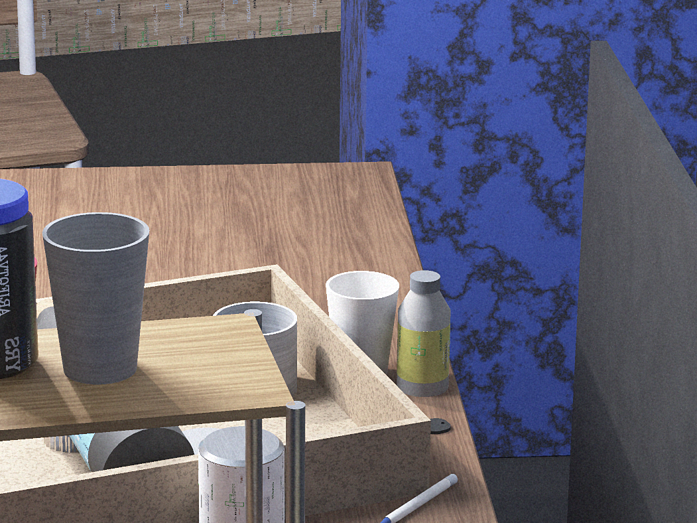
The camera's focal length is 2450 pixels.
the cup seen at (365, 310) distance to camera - 2.44 m
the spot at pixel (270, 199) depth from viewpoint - 2.97 m
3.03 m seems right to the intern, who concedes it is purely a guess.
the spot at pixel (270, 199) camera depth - 2.97 m
